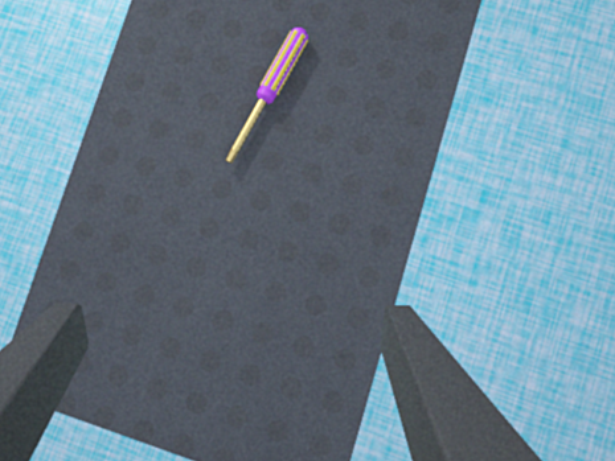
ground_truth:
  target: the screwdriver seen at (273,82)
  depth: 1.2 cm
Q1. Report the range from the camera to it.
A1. Roughly 38.9 cm. The 1.2 cm figure must have the wrong number or unit.

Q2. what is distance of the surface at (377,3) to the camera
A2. I'd say 41 cm.

